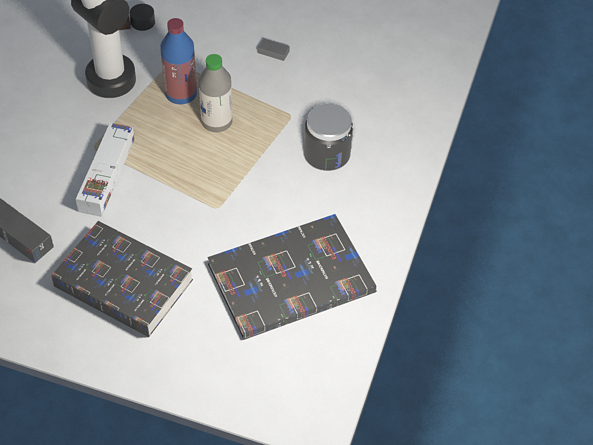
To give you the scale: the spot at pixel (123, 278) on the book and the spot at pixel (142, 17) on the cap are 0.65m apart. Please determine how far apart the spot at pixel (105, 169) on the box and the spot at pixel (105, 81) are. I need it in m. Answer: I get 0.23m.
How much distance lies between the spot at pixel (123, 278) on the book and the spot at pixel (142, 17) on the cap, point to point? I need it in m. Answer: 0.65m, as you mentioned.
